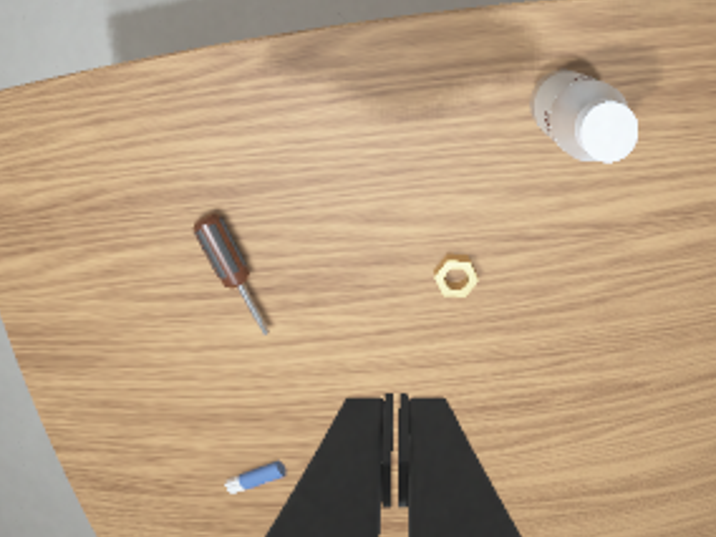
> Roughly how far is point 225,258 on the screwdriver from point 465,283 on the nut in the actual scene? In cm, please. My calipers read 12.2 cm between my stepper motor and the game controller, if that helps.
Around 16.2 cm, point to point.
